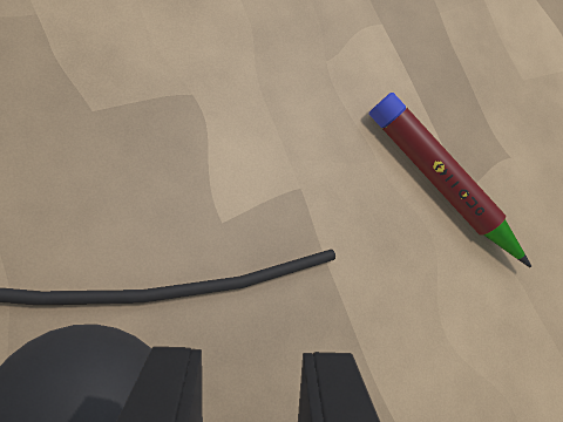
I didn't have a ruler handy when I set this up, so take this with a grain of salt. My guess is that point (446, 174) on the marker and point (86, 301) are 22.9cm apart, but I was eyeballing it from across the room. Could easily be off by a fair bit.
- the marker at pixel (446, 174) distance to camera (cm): 24.1
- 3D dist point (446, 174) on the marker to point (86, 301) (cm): 17.3
